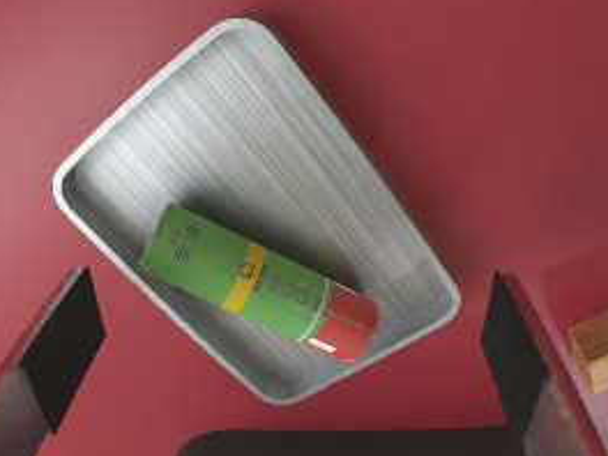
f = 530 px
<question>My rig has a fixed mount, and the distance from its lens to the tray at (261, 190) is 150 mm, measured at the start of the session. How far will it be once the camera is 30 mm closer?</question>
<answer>Going by the figure you gave, it's 120 mm.</answer>
